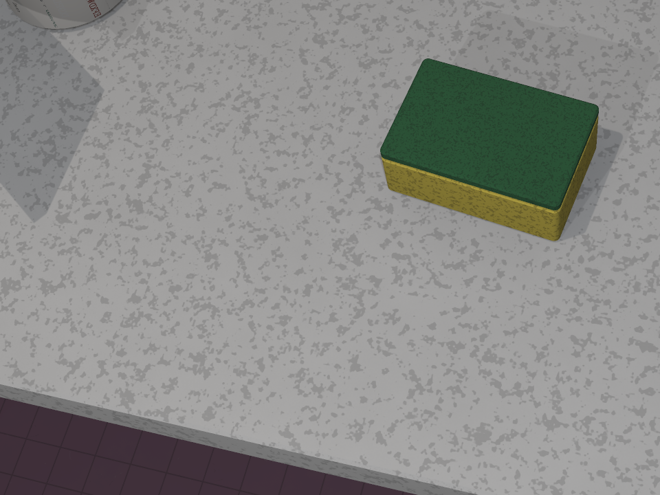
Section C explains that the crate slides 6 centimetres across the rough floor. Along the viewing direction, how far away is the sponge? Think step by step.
Real size ≈ 10.3 cm
Edge pixels: (396, 116), (584, 176)
Size in pixels = √((584 - 396)² + (176 - 116)²) = 197 px
Focal length ≈ 1270 px
Depth = focal length × real size / size in pixels = 1270 × 10.3 / 197 = 66.4 cm
